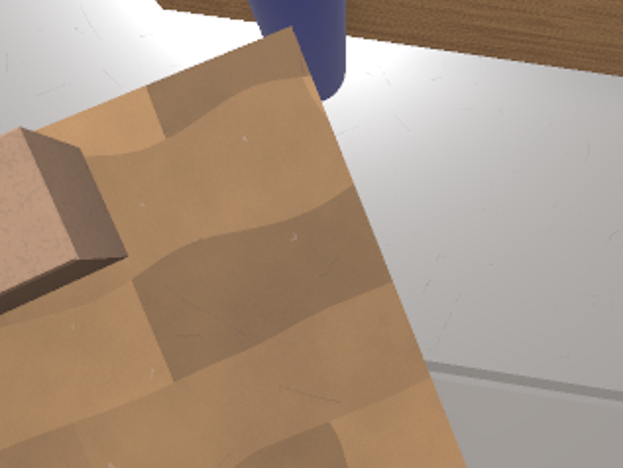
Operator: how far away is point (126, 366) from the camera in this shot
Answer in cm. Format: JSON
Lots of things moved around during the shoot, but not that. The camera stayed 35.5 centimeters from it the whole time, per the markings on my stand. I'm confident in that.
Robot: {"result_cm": 35.5}
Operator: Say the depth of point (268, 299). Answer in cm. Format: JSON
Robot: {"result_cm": 35.3}
